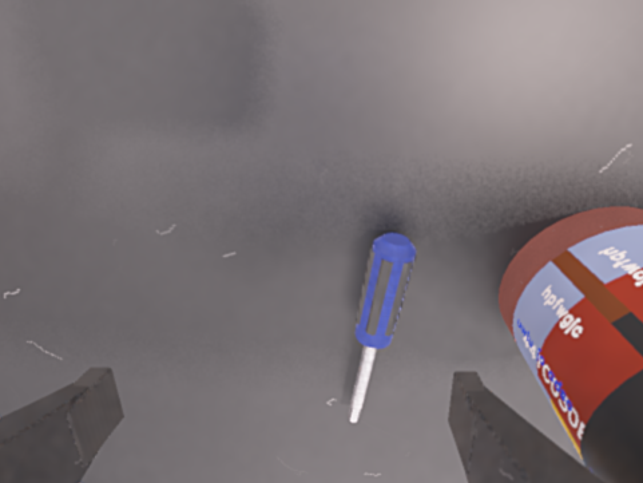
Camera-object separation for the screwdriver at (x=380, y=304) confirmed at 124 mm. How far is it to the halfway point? 62 mm.
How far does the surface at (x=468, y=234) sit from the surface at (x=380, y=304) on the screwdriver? 41 mm.
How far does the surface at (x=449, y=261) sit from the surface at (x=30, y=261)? 168 mm.
